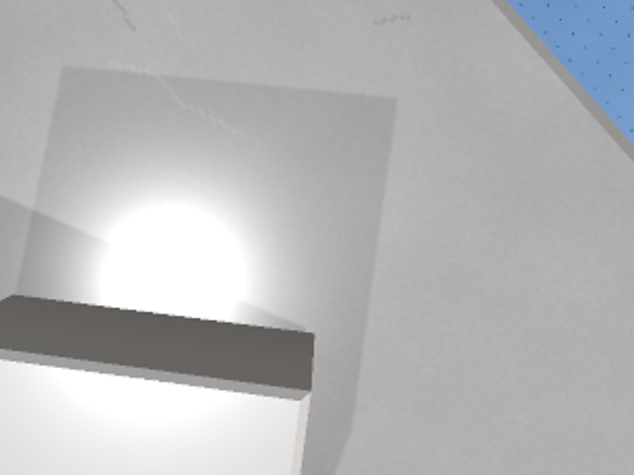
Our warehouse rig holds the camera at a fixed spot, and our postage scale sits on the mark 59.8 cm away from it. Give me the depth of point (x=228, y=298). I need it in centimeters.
It's 20.1cm away.
